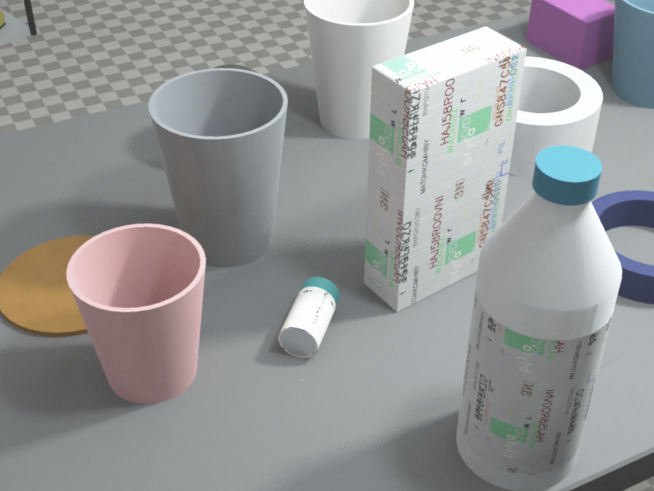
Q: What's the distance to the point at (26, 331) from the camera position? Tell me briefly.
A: Estimated at 641 millimetres.
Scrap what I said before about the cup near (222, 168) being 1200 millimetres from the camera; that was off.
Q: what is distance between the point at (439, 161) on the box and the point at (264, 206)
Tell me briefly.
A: roughly 133 millimetres
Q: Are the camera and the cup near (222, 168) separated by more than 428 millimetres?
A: Yes
